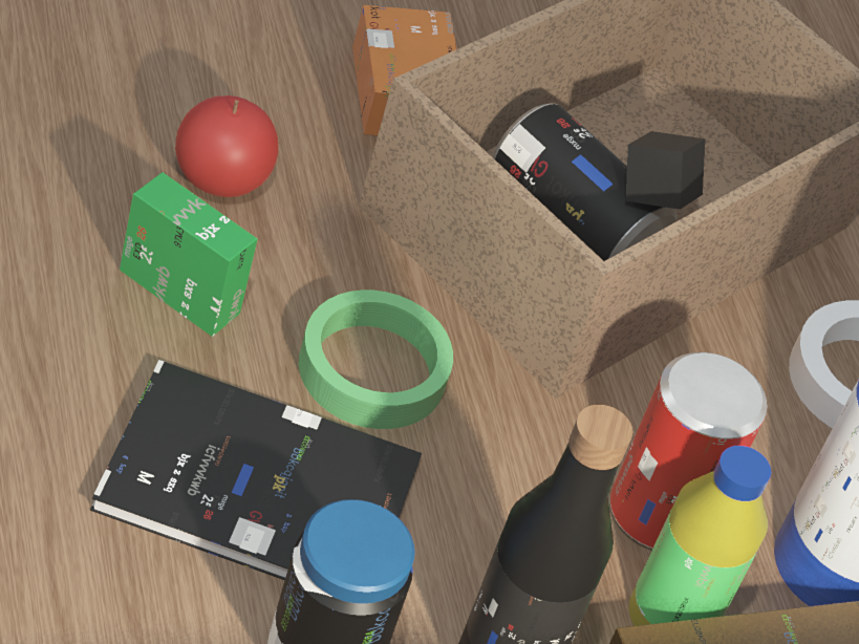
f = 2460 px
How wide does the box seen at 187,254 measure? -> 0.3 feet
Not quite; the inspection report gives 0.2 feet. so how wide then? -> 0.2 feet
